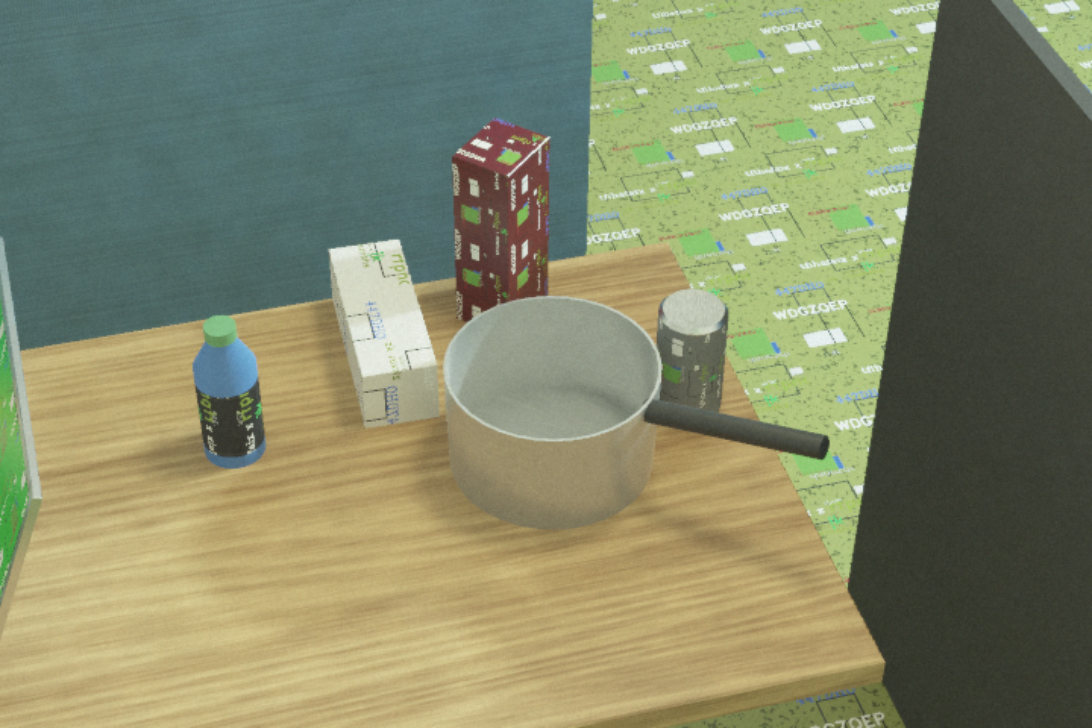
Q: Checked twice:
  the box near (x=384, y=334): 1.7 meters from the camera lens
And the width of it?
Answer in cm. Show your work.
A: Depth ≈ 170.0 cm (as stated)
Endpoints: (345, 342), (423, 323)
Size in pixels = √((423 - 345)² + (342 - 323)²) = 80 px
Focal length ≈ 2020 px
True size = depth × size in pixels / focal length = 170.0 × 80 / 2020 = 6.7 cm
